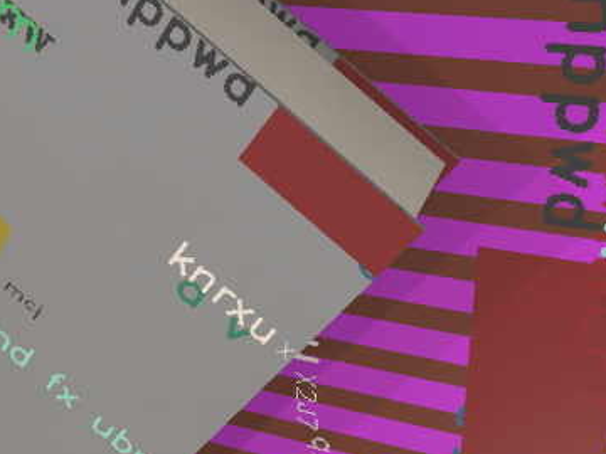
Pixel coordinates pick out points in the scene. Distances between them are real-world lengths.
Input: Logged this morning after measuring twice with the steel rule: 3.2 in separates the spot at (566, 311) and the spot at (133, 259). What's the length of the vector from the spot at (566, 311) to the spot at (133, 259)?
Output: 3.2 in
